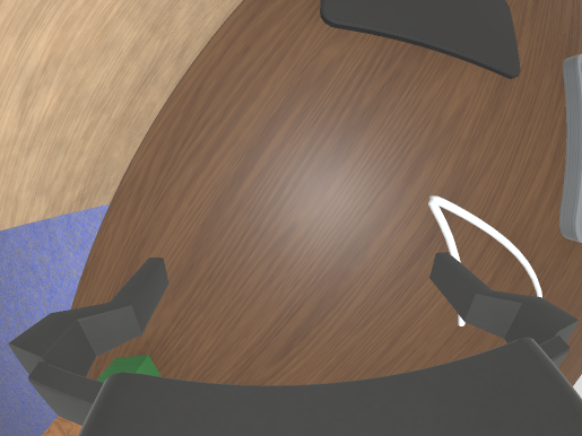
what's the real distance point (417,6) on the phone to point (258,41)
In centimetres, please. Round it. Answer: roughly 10 centimeters
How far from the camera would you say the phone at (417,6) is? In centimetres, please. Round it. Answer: roughly 12 centimeters
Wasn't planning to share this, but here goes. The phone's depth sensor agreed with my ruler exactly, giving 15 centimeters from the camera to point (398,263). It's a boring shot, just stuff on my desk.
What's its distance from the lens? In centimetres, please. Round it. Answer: 15 centimeters
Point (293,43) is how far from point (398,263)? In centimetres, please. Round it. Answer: roughly 13 centimeters
